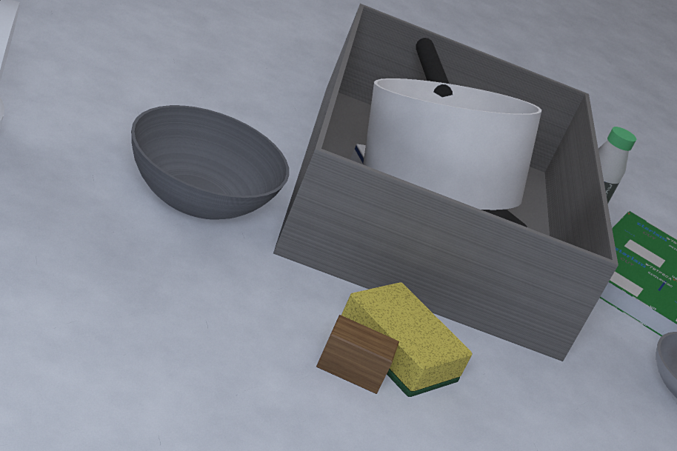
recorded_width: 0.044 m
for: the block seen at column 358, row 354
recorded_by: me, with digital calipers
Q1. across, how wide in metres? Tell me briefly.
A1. 0.044 m

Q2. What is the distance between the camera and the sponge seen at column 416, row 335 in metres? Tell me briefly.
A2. It's 0.817 m away.

